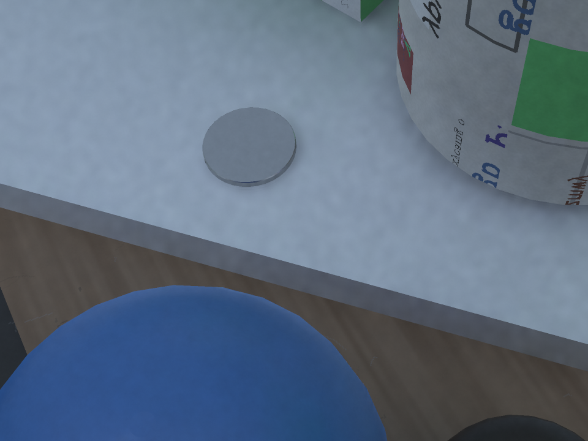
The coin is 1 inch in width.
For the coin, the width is 1 inch.
